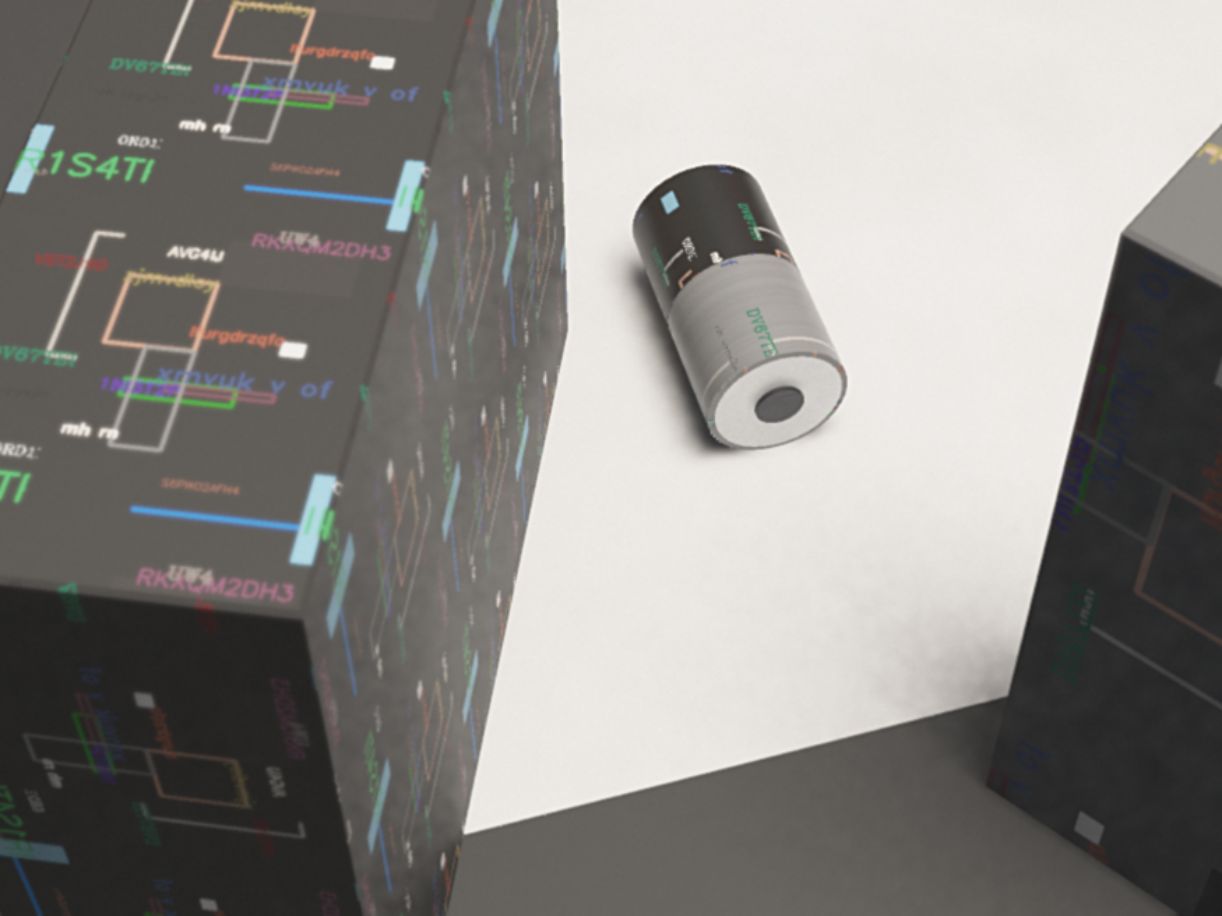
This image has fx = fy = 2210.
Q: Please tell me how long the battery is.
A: 6.8 cm.
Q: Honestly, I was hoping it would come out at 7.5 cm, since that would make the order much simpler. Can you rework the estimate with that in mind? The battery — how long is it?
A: 6.8 cm.
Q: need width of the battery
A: 3.2 cm.
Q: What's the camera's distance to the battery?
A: 48.9 cm.
